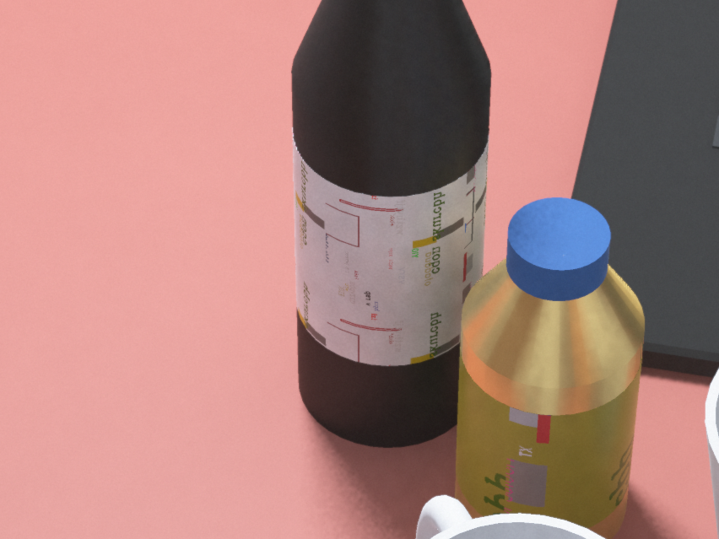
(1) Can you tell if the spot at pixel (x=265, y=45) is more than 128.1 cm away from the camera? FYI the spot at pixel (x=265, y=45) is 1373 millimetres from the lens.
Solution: Yes.
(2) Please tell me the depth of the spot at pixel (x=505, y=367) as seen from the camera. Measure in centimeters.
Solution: 108.7
